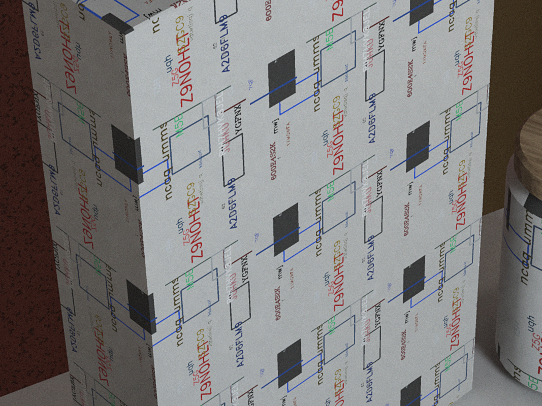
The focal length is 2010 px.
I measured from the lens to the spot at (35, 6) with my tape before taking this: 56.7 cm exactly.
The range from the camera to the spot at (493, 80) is 144.3 cm.
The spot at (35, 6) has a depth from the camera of 56.7 cm.
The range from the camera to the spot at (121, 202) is 58.3 cm.
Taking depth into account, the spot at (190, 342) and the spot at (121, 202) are 6.3 cm apart.
